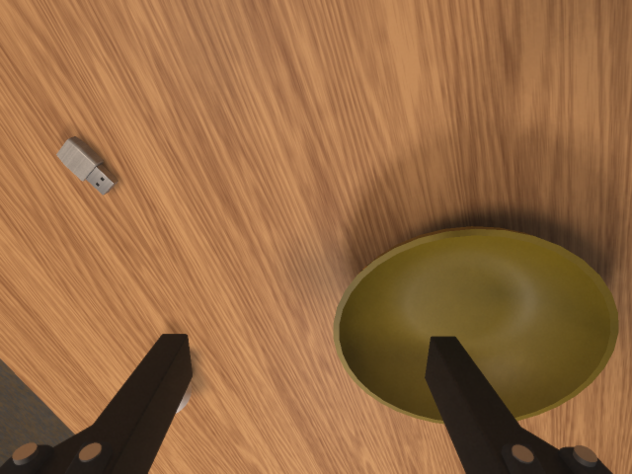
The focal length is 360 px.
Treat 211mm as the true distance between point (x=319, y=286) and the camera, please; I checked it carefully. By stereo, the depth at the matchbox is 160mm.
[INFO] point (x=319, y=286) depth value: 211mm
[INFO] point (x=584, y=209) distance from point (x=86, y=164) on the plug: 247mm
